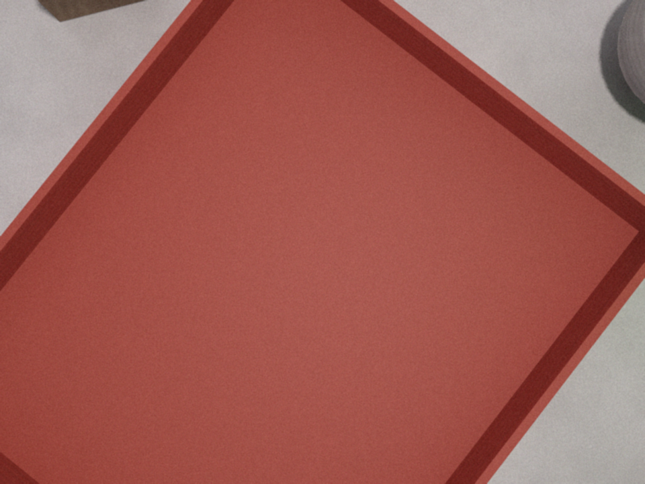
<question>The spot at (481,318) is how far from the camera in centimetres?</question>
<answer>about 28 centimeters</answer>
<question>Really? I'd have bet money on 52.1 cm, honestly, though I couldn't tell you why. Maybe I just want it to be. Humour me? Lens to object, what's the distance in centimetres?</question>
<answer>about 28 centimeters</answer>
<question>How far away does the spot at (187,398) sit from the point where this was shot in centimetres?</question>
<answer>about 27.9 centimeters</answer>
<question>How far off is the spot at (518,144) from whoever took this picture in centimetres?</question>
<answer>about 28.3 centimeters</answer>
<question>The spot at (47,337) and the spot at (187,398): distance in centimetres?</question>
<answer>about 5.8 centimeters</answer>
